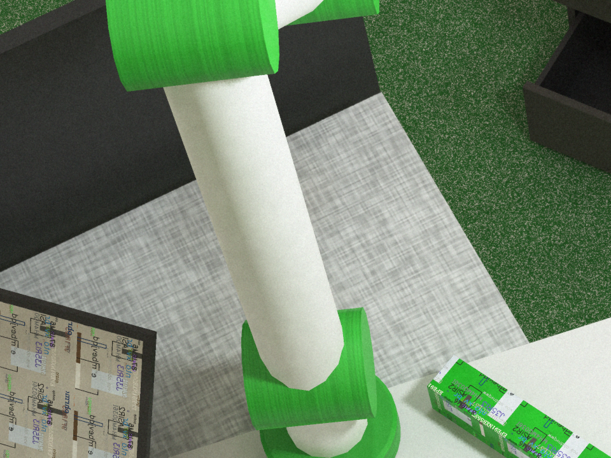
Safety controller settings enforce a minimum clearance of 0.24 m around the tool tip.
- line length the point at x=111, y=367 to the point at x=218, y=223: 0.32 m
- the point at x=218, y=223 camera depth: 1.91 m
